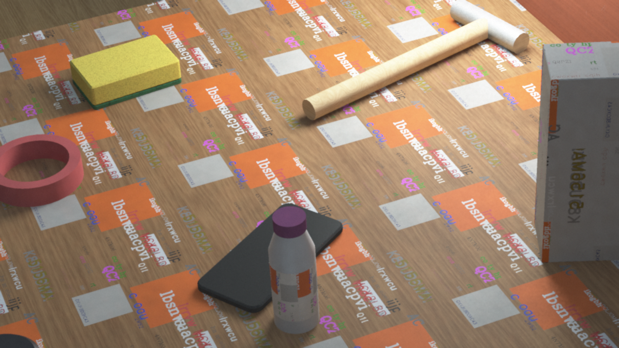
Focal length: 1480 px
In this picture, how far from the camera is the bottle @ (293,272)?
1.32 m.
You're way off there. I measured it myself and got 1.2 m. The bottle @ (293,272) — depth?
1.2 m.
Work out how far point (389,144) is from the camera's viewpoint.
1.46 m.
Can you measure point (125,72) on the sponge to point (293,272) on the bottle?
0.42 m.
